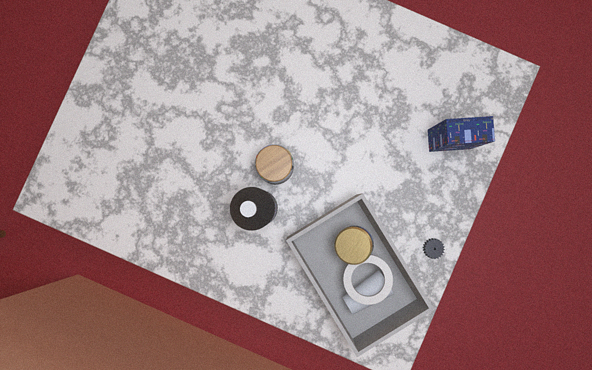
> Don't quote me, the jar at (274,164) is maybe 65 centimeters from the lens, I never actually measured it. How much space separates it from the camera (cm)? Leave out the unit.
118.7
